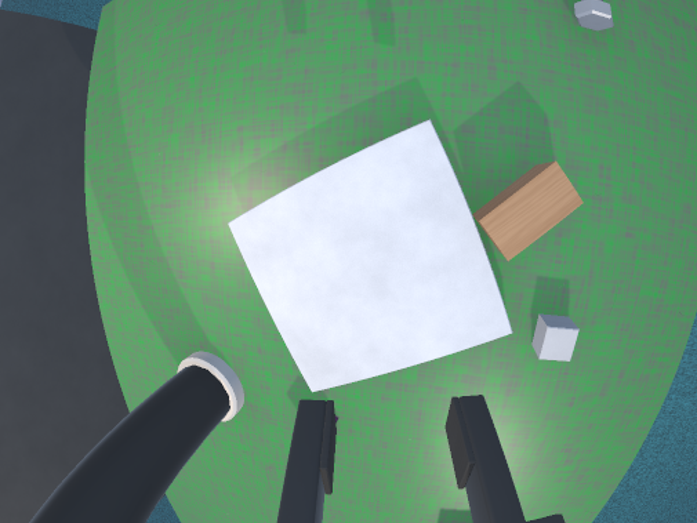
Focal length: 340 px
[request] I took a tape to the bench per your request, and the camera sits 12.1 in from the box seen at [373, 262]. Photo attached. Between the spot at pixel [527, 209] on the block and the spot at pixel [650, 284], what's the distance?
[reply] 8 in.
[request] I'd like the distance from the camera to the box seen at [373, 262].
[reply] 12.1 in.
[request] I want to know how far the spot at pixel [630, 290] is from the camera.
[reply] 10.8 in.
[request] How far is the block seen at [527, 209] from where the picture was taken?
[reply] 9.4 in.
